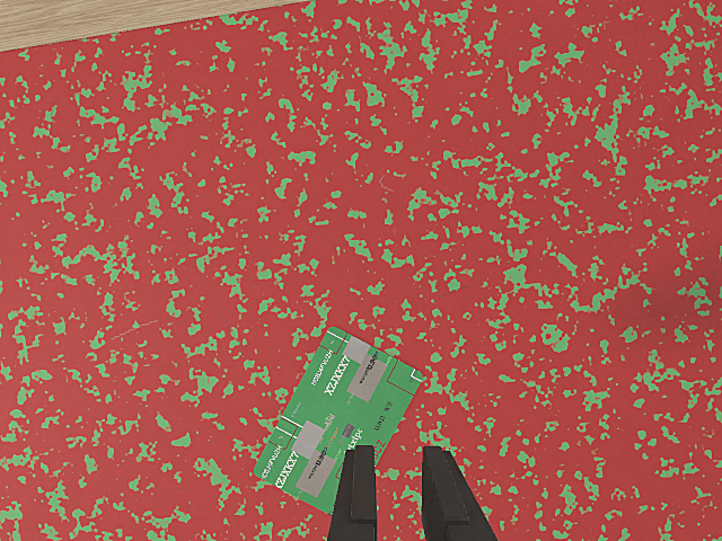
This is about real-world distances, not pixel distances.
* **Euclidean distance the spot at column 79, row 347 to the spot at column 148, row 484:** 78 millimeters.
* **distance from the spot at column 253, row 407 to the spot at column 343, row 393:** 47 millimeters.
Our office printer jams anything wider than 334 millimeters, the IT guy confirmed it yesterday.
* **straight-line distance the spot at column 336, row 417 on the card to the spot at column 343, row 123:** 149 millimeters.
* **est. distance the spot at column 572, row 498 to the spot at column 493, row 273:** 122 millimeters.
